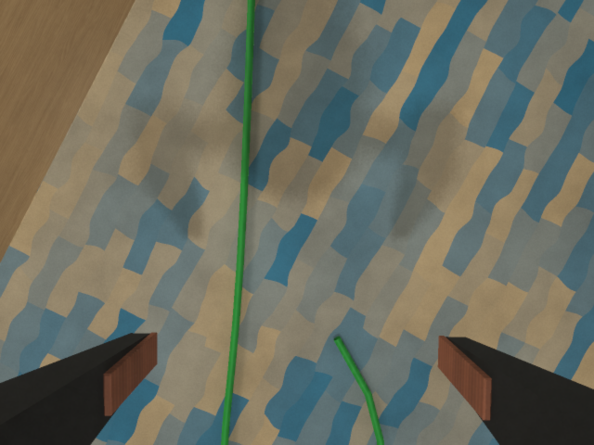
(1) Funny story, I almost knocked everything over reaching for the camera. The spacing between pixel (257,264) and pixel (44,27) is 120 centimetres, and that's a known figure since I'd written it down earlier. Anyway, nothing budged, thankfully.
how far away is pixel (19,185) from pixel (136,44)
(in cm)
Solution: 107.4 cm
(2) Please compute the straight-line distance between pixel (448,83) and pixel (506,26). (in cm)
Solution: 5.1 cm
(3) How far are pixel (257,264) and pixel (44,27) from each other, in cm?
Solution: 120 cm
